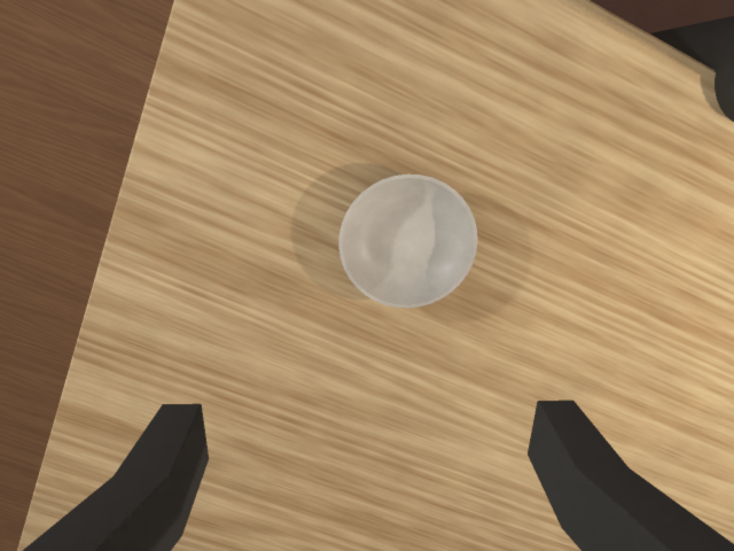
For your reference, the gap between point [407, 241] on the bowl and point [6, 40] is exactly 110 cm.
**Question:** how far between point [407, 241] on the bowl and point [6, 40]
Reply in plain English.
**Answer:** 110 cm

